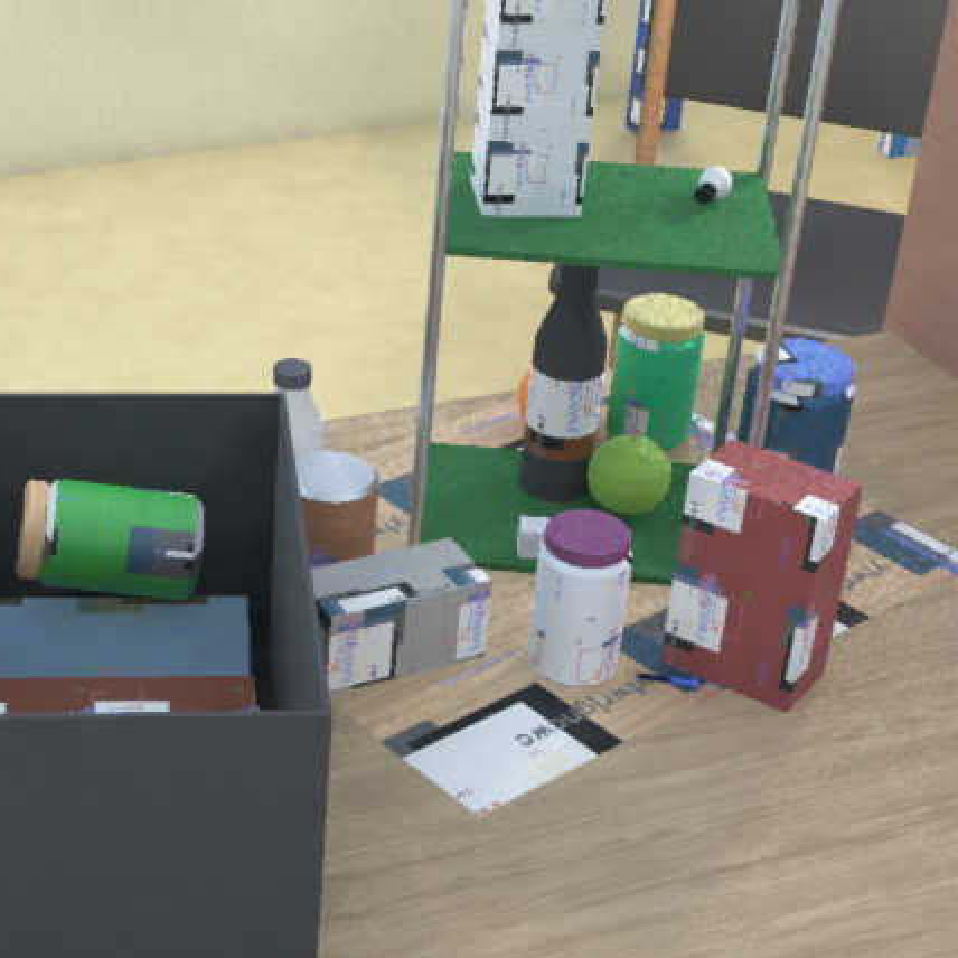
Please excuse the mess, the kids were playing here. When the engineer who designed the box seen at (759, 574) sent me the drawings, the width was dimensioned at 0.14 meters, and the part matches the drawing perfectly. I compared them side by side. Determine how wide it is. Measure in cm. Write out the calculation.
True size ≈ 14.0 cm (your figure)
So the width is 14.0 cm.
